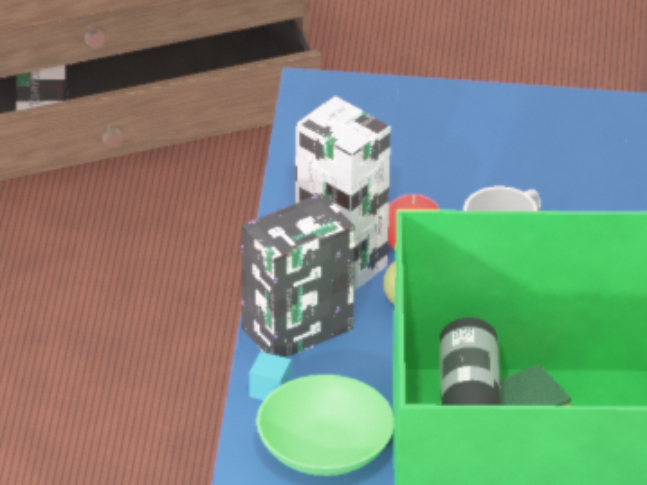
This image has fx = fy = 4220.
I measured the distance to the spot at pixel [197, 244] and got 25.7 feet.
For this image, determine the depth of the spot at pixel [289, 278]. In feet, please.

That's 20 feet.

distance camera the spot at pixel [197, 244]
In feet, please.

According to the information above, 25.7 feet.

